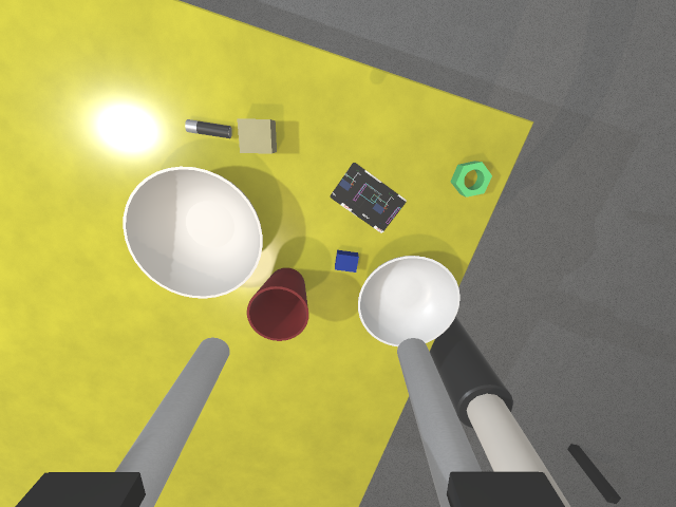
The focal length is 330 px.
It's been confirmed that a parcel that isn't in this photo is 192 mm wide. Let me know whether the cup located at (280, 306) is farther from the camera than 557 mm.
No.
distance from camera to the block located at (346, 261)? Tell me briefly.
Depth: 435 mm.
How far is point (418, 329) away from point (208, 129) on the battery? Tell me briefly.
375 mm or so.
